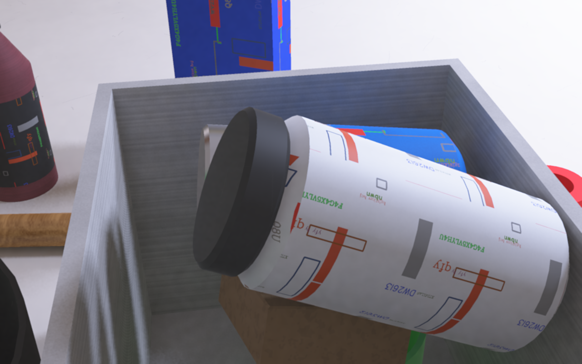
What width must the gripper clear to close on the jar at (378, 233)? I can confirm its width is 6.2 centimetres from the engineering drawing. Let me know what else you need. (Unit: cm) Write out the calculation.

True size = 6.2 cm (your figure)
No estimate is needed, so the answer is 6.2 cm.
